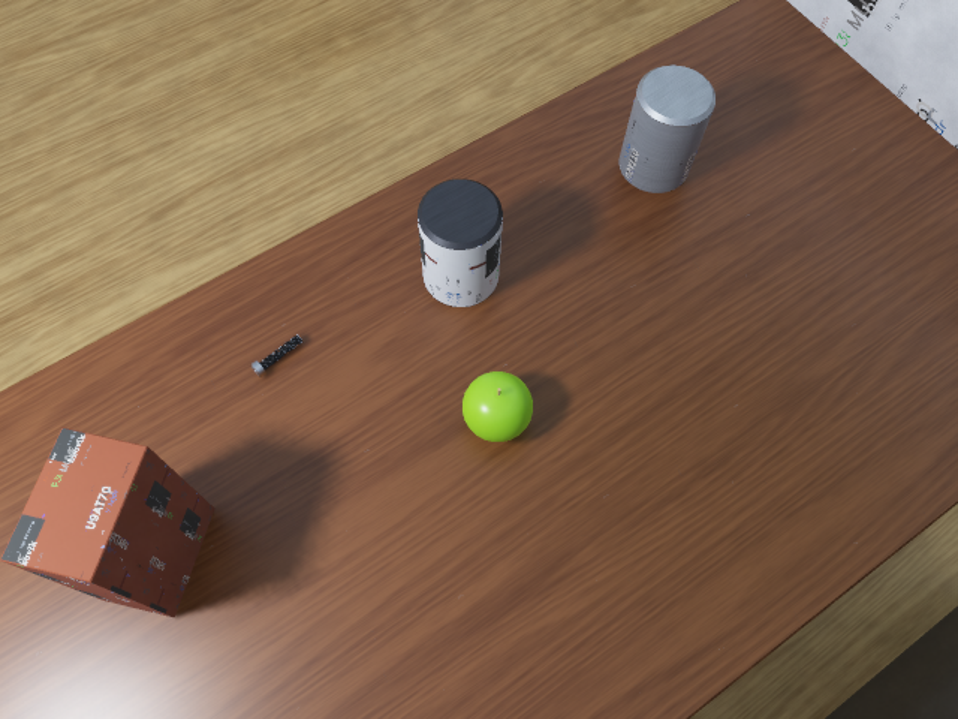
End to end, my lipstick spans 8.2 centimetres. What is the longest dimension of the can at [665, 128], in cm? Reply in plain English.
Along its longest axis, the can at [665, 128] measures 12.4 centimetres.
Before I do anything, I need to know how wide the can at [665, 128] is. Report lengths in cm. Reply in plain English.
The can at [665, 128] has a width of 6.9 centimetres.
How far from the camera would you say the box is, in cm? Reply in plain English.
Relative to the camera, the box sits at a depth of 53.4 centimetres.
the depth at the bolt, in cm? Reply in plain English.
The camera is separated from the bolt by 75.6 centimetres.
